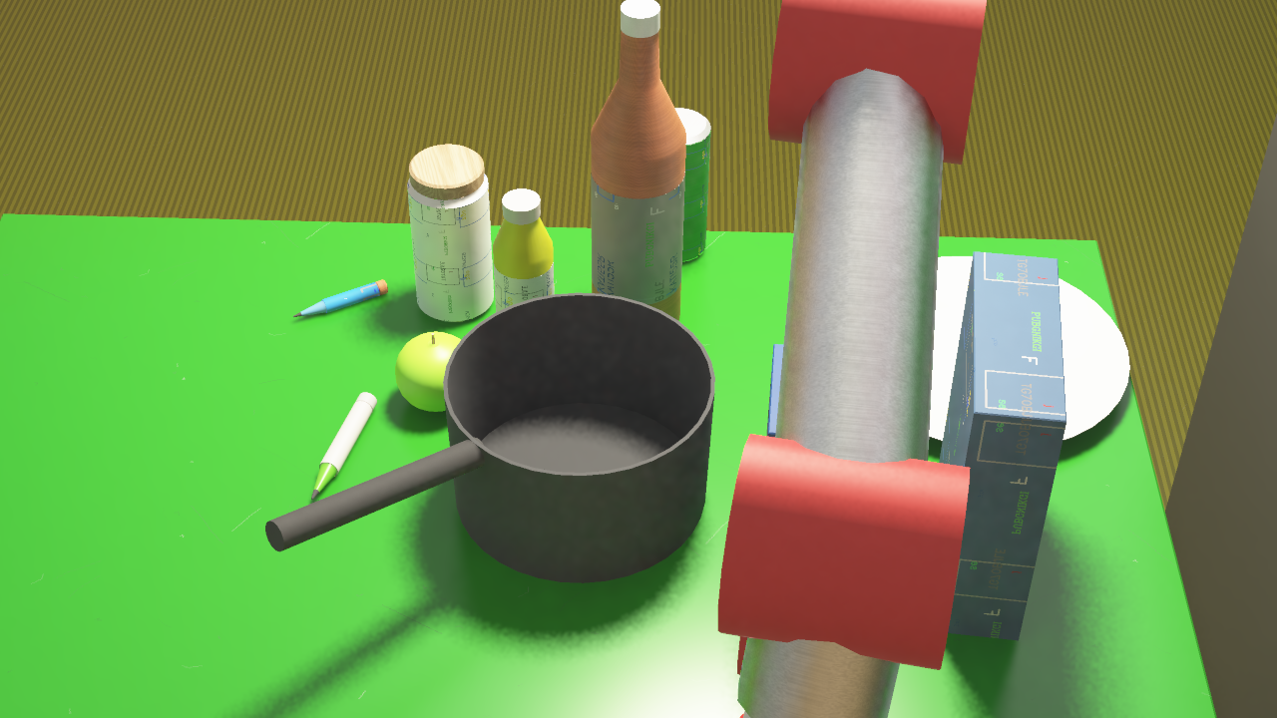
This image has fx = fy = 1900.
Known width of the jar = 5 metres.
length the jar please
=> Around 0.15 metres, longest side.
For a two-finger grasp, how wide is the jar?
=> It looks closer to 0.06 metres, so I'd double-check that 5 metres.
